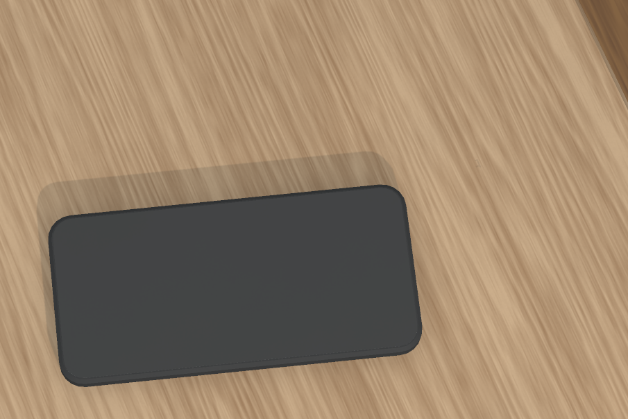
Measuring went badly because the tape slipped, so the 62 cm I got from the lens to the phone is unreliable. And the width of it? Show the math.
Depth ≈ 115.6 cm
Edges: (226, 200), (243, 370)
Span in pixels = √((243 − 226)² + (370 − 200)²) = 171 px
Focal length ≈ 2930 px
Physical span = depth × span in pixels ÷ focal length = 115.6 × 171 ÷ 2930 = 6.7 cm
